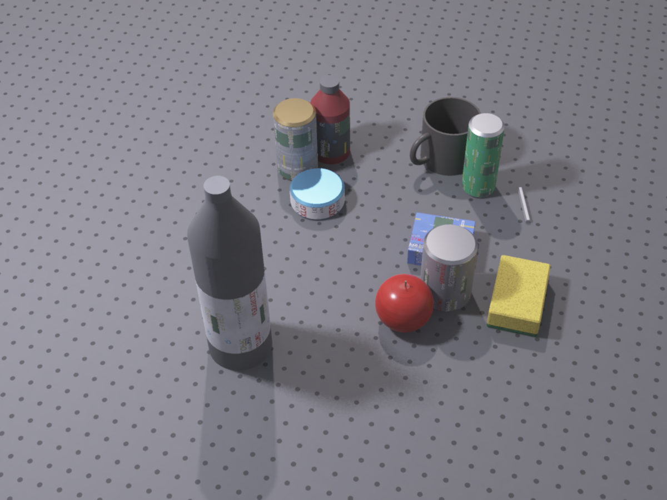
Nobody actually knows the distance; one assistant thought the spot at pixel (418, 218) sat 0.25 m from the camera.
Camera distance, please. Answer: about 1.45 m
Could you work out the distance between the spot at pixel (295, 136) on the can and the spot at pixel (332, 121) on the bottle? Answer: about 0.07 m
